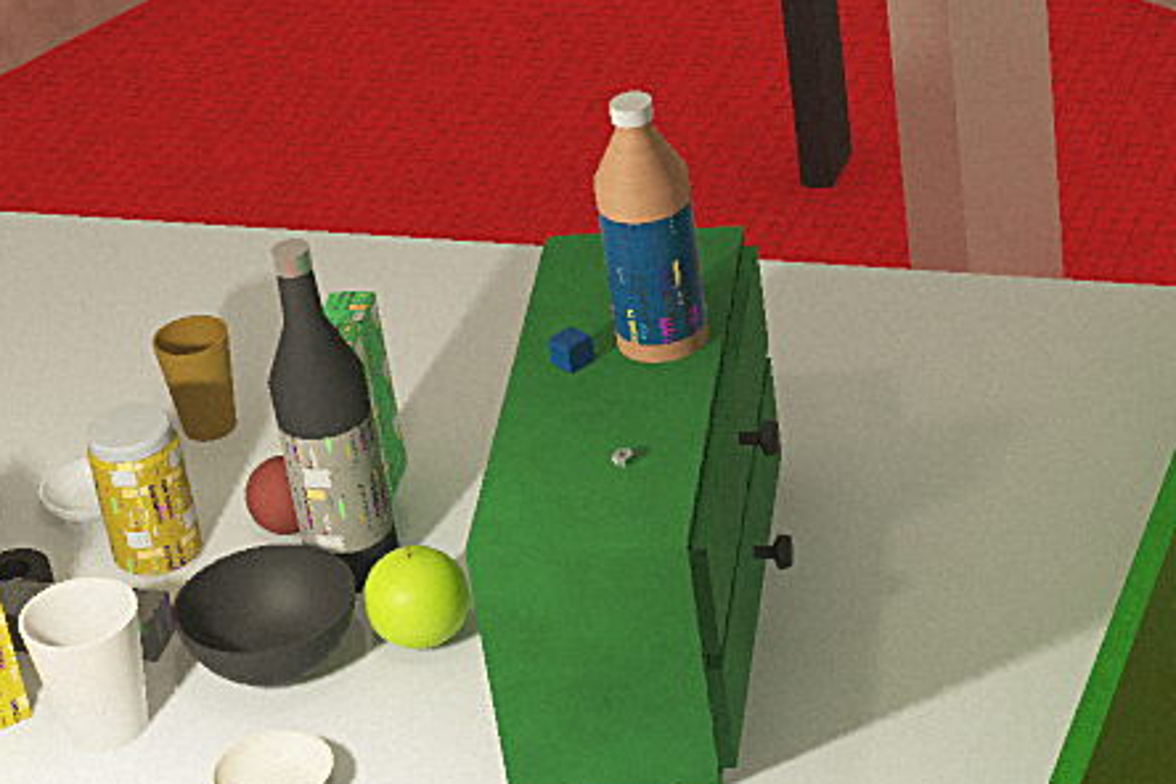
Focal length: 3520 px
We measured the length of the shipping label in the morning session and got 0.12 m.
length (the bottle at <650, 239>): 0.21 m
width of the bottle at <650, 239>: 0.07 m
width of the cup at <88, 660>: 0.08 m
